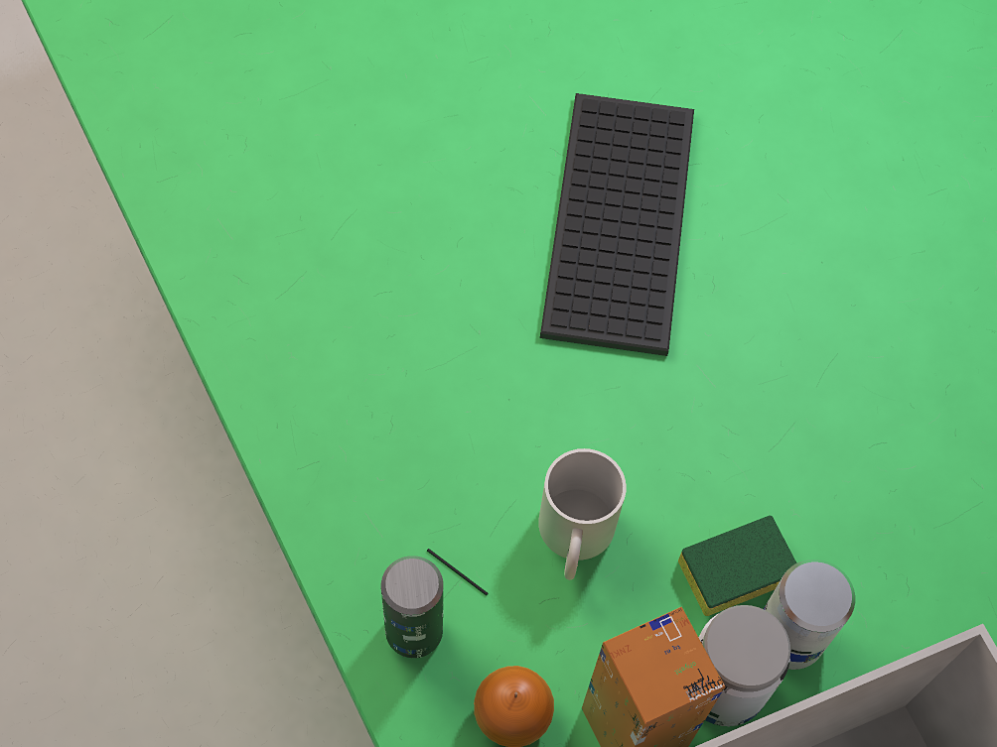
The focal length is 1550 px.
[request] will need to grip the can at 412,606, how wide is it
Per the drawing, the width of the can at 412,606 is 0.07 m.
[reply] 0.07 m.
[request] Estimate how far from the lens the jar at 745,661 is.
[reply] 1.82 m.
